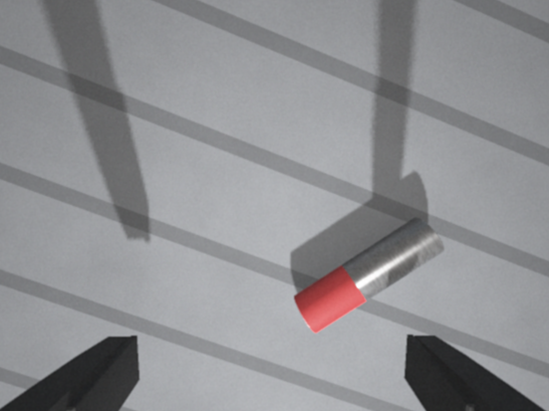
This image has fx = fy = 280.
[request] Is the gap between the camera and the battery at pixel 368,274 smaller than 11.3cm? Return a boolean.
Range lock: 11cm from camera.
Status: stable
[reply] true
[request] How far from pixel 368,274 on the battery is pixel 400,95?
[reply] approx. 7.7cm
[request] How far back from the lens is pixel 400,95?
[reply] approx. 12cm
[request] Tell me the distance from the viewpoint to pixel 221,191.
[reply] approx. 12.3cm
